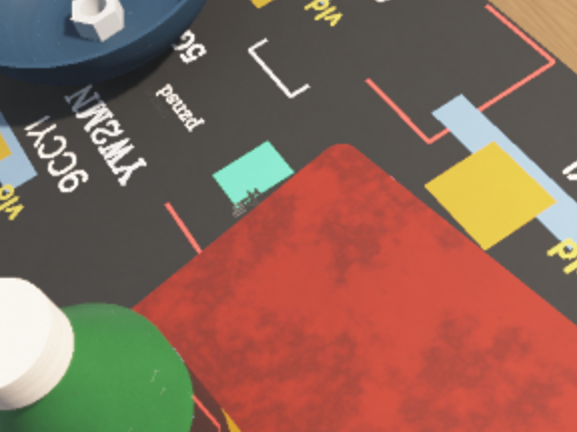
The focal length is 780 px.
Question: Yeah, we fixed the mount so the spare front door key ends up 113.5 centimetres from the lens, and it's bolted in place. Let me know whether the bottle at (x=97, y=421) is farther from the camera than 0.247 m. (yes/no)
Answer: no

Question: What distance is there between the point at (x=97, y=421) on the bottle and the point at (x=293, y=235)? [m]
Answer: 0.186 m

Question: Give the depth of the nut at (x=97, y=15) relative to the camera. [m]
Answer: 0.457 m

